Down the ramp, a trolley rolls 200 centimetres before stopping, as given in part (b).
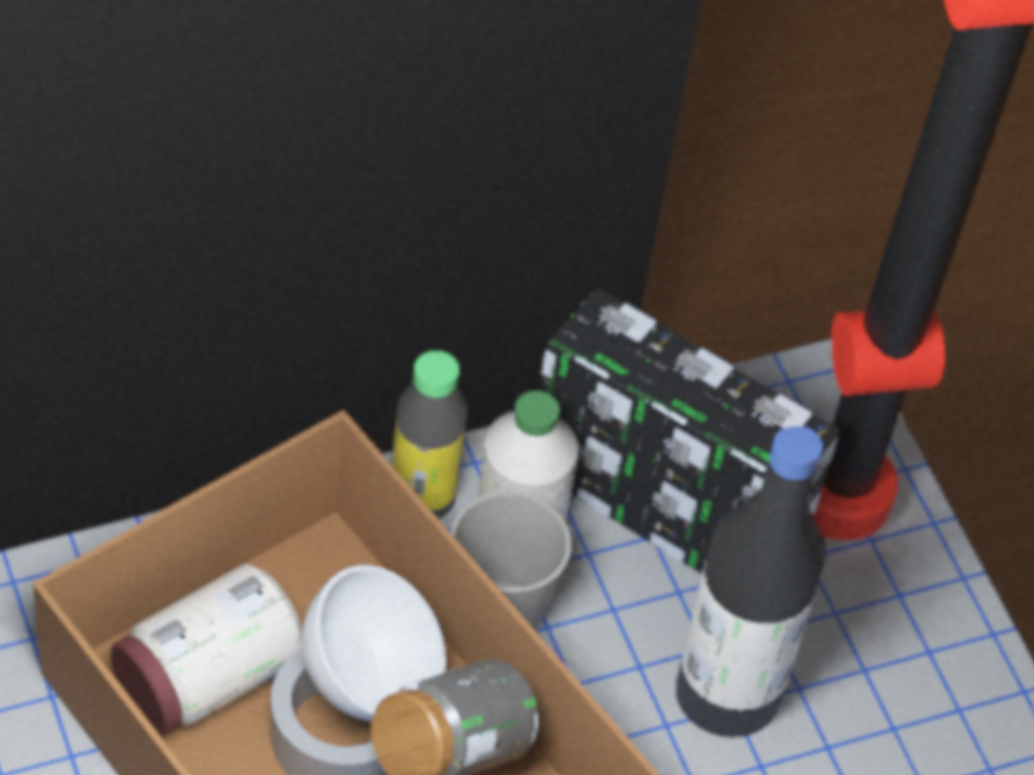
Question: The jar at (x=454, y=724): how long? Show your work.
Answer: Distance ≈ 199.4 cm
Opposite edges: (375, 750), (531, 698)
Apparent span = sqrt((531 - 375)^2 + (750 - 698)^2) = 164 px
Focal length ≈ 2990 px
Physical span = distance * apparent span / focal length = 199.4 * 164 / 2990 = 10.9 cm
